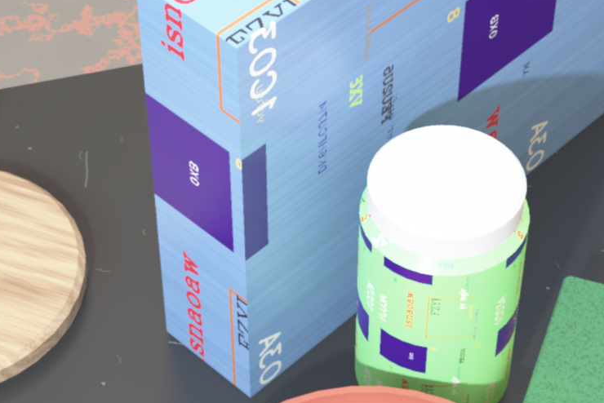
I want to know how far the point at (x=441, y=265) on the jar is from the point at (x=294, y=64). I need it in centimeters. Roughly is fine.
10 cm.
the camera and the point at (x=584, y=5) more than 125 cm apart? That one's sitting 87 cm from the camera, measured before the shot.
No.
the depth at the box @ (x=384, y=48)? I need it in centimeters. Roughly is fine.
75 cm.
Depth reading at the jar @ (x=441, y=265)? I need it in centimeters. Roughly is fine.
73 cm.
